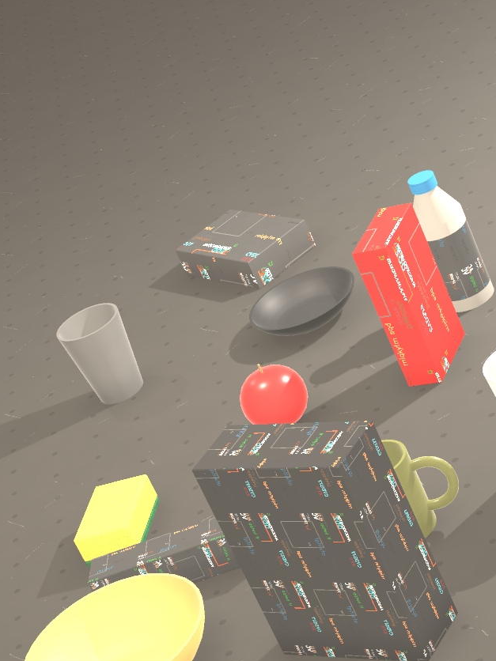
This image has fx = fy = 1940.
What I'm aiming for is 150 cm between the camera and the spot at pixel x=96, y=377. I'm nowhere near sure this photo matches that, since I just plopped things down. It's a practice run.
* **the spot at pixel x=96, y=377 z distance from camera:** 230 cm
